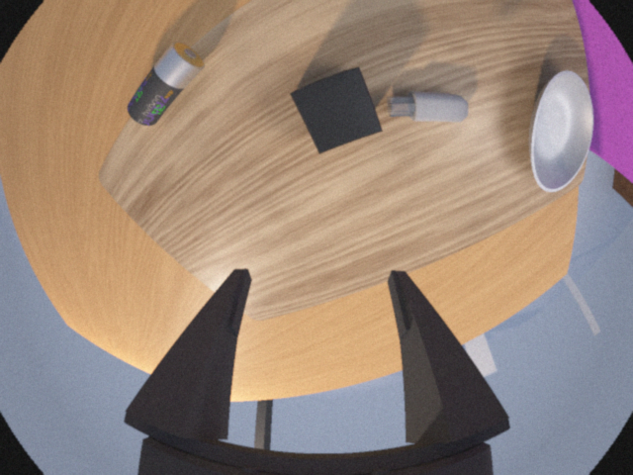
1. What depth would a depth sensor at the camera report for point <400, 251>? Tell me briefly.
Roughly 198 mm from the viewpoint.
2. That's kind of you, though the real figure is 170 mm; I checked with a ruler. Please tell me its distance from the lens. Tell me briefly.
I'll go with the given 170 mm.
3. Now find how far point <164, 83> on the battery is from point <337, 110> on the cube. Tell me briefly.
It comes to 82 mm.
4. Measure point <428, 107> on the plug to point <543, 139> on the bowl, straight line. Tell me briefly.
I get 114 mm.
